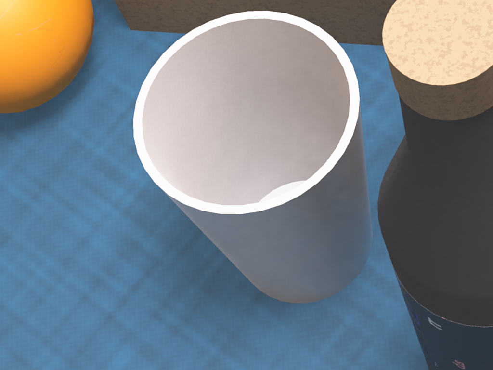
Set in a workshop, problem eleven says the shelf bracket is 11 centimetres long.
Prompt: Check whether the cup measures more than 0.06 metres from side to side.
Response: Yes

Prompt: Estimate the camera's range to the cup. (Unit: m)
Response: 0.576 metres

